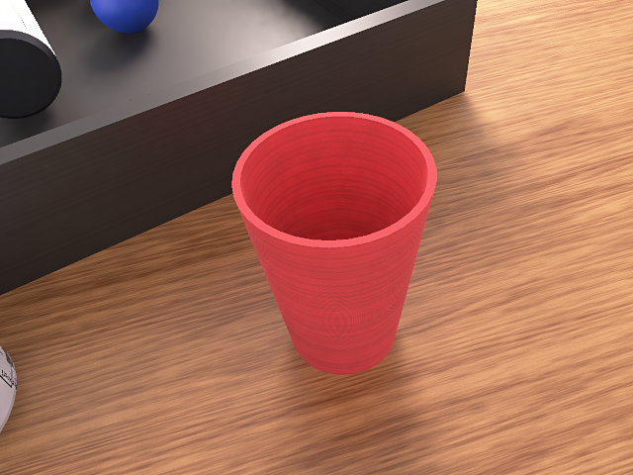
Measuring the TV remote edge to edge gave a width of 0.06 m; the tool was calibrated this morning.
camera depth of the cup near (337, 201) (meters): 0.252
